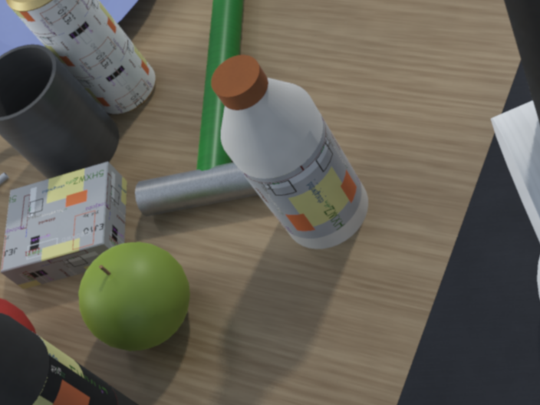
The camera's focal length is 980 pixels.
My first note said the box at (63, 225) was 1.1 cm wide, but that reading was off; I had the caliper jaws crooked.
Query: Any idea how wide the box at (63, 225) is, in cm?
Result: 9.1 cm.
